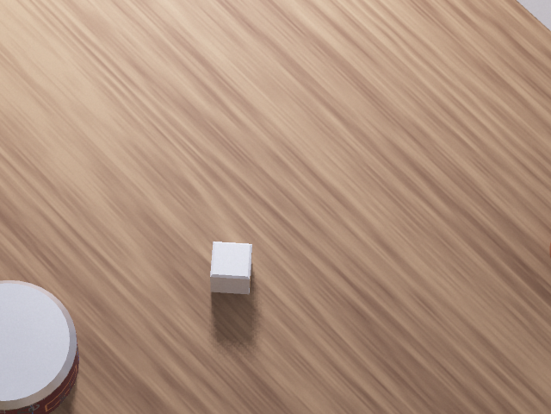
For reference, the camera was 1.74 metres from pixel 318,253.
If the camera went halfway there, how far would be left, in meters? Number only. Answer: 0.87
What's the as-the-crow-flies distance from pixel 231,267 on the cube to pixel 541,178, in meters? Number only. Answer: 0.25
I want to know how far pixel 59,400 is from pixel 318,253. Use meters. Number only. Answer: 0.22
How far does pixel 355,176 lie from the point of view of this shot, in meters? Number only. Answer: 1.77
